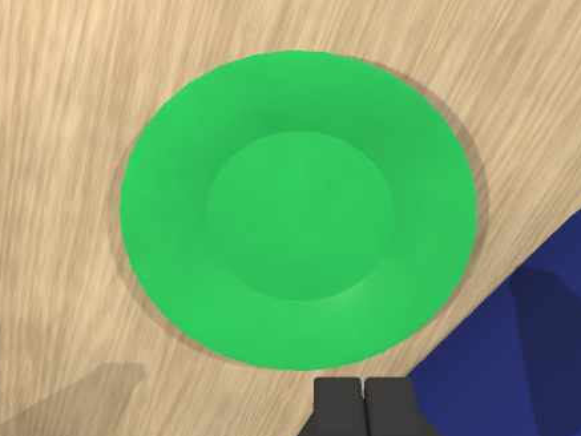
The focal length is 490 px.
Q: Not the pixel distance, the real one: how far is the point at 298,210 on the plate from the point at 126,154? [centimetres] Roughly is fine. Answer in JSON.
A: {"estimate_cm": 8}
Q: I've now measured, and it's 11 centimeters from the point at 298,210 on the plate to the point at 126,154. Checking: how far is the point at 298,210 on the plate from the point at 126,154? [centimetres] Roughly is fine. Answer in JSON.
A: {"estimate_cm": 11}
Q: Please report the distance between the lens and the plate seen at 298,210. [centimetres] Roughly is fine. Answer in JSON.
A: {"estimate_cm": 31}
